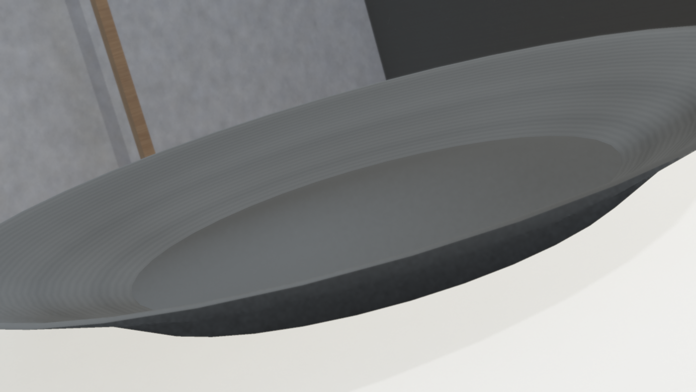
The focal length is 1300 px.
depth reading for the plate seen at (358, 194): 36 centimeters
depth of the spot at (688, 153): 23.6 centimeters
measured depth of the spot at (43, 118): 356.1 centimeters
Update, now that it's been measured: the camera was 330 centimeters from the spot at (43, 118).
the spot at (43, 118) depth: 330 centimeters
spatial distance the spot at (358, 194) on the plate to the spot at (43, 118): 307.2 centimeters
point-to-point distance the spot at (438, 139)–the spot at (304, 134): 4.4 centimeters
